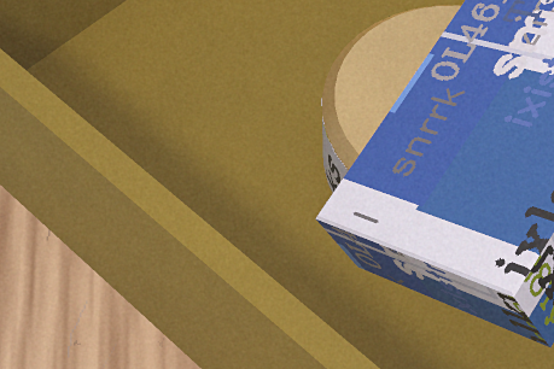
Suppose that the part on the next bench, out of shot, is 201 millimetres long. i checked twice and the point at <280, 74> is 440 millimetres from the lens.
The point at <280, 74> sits 440 millimetres from the camera.
